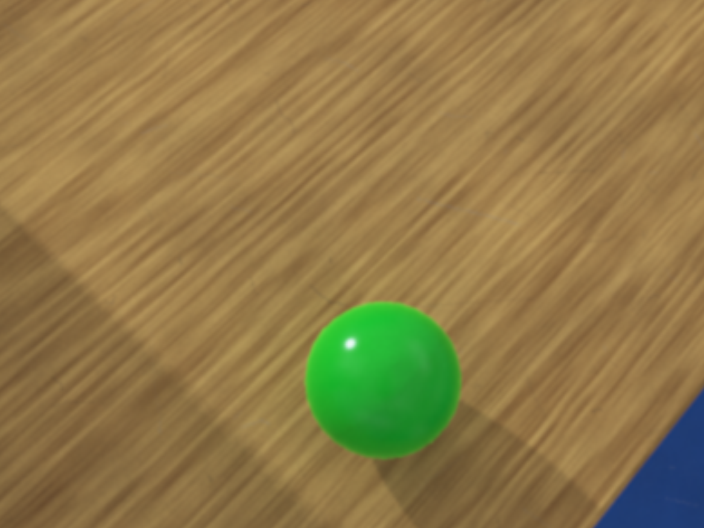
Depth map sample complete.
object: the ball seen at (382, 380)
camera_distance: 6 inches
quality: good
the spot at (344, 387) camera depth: 6 inches
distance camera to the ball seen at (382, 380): 6 inches
